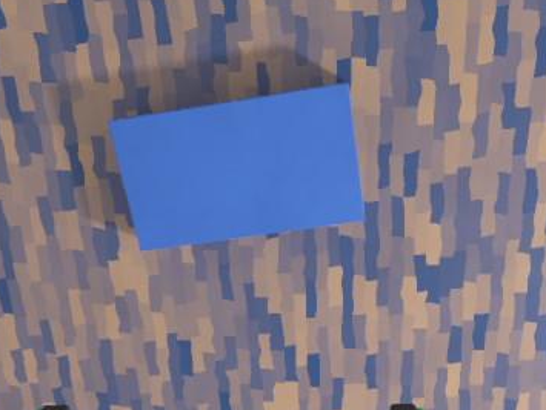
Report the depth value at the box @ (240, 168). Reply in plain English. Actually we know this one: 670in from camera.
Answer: It looks closer to 16.5in, so I'd double-check that 670in.
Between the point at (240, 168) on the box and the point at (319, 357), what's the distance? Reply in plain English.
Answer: I get 7.4in.
